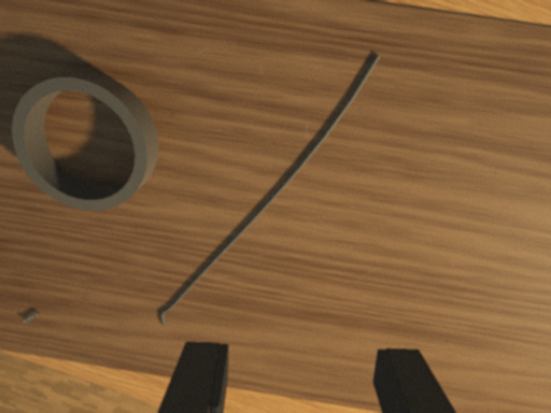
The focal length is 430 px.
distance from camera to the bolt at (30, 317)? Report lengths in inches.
roughly 15.1 inches
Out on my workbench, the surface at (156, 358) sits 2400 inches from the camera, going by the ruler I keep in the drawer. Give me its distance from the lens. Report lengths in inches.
I think there's been a mix-up: it looks like 15.6 inches, not 2400 inches.
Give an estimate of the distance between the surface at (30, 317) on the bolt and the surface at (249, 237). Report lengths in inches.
roughly 8.4 inches
